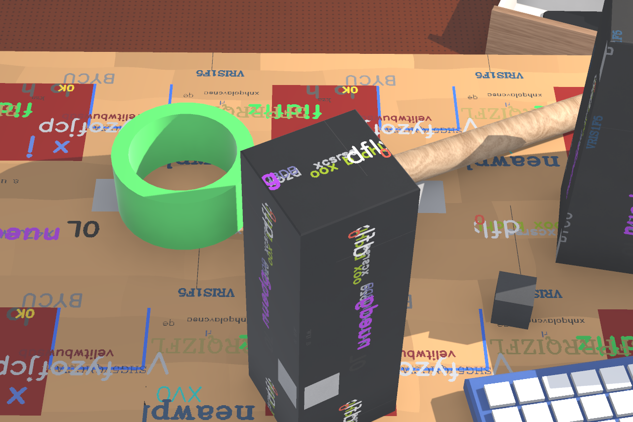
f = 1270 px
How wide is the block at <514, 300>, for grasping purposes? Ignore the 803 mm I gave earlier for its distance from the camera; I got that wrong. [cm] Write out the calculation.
Depth ≈ 83.4 cm
Edges: (494, 296), (533, 303)
Size in pixels = √((533 − 494)² + (303 − 296)²) = 40 px
Physical size = depth × size in pixels / focal length = 83.4 × 40 / 1270 = 2.6 cm
